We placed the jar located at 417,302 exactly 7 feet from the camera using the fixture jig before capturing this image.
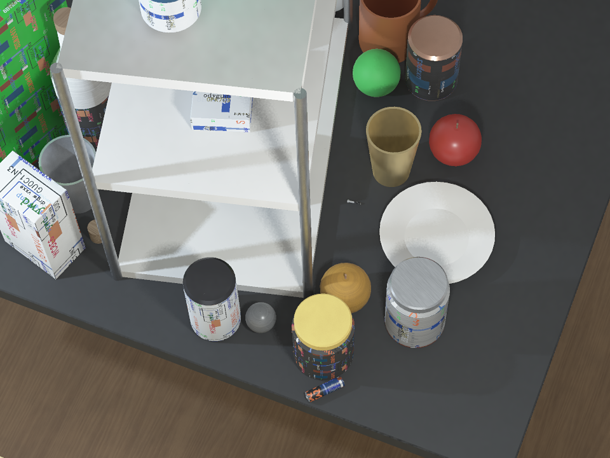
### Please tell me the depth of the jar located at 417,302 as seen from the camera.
7 feet

